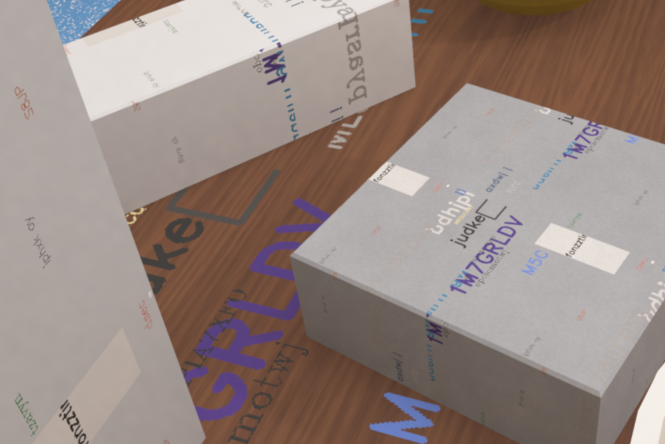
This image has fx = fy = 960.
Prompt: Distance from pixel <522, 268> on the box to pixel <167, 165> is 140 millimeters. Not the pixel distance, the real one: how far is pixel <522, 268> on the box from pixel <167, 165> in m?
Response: 0.14 metres

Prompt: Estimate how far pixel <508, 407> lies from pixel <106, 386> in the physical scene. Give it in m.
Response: approximately 0.098 metres

